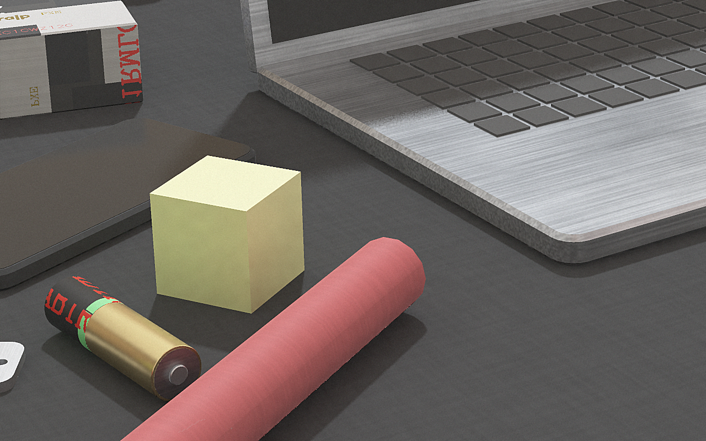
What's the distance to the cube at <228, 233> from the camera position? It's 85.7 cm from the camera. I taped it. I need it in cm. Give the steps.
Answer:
Depth = 85.7 cm (given)
No estimate is needed, so the answer is 85.7 cm.
